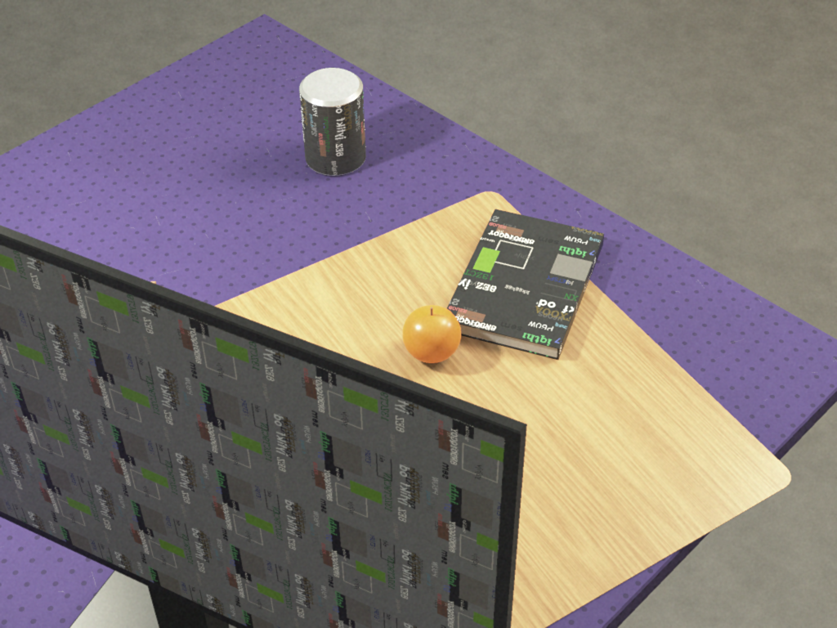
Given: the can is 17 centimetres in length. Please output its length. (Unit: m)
According to the information above, 0.17m.
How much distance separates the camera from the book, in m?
That's 1.92m.
